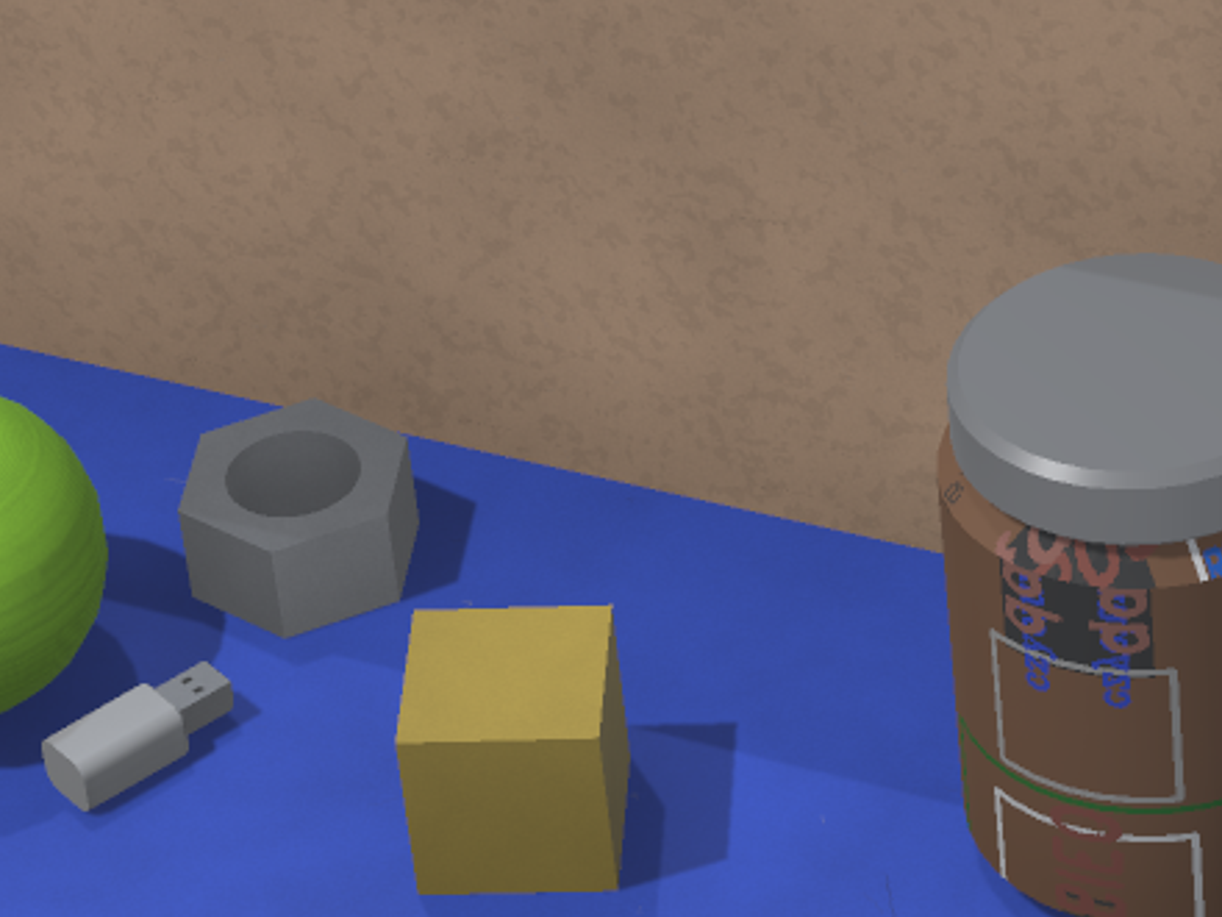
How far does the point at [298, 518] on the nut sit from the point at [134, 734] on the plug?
54mm
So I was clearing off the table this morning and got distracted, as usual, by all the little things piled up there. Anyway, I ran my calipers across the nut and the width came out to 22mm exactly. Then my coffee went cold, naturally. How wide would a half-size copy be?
11mm
